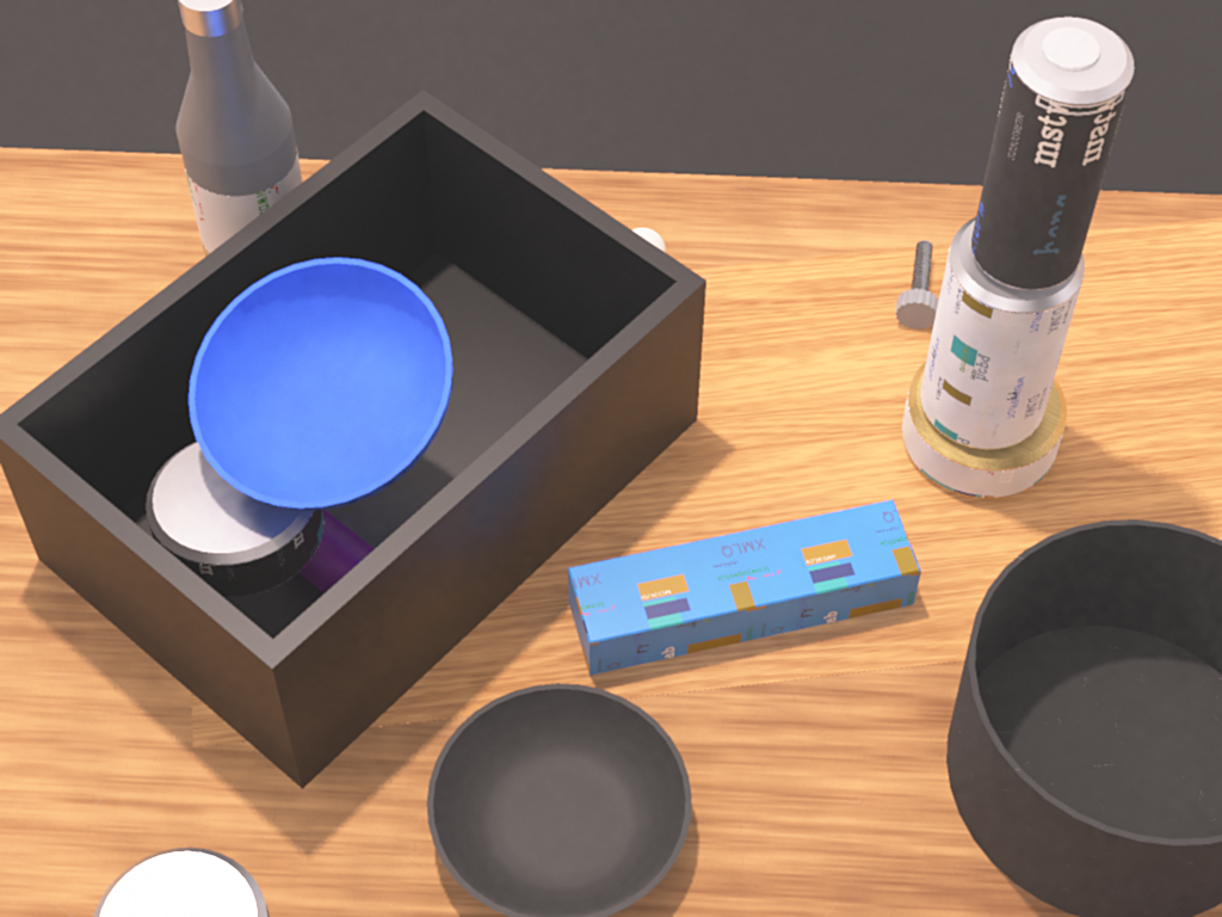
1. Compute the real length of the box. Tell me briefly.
Probably 17.7 cm.
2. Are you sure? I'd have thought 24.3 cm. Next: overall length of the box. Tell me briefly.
It's about 17.7 cm long.
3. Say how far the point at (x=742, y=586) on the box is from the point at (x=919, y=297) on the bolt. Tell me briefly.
Roughly 22.4 cm.
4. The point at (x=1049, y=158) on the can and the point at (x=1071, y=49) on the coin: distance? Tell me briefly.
It comes to 4.9 cm.
